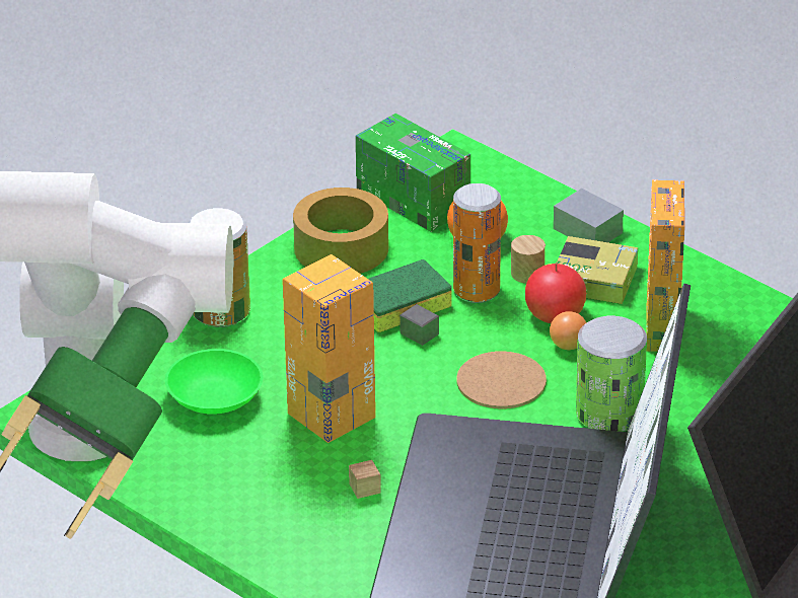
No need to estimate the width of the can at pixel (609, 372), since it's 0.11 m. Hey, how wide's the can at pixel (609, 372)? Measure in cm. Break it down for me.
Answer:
Physical span ~ 11.0 cm (as stated)
Answer: 11.0 cm
